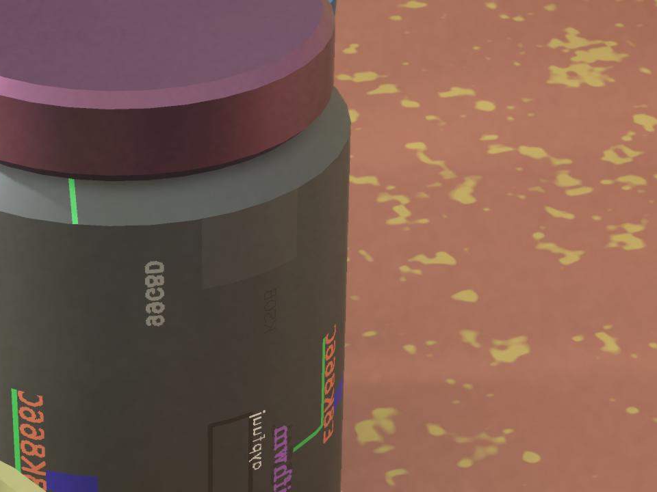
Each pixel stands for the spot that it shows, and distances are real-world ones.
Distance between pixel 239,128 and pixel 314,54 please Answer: roughly 1.9 centimeters
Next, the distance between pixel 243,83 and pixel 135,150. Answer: roughly 1.9 centimeters
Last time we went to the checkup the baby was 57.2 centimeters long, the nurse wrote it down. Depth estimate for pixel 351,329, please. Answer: roughly 56.9 centimeters
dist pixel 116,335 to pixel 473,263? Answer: roughly 23.7 centimeters
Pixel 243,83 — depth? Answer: roughly 36.3 centimeters
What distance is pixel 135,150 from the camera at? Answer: roughly 36 centimeters
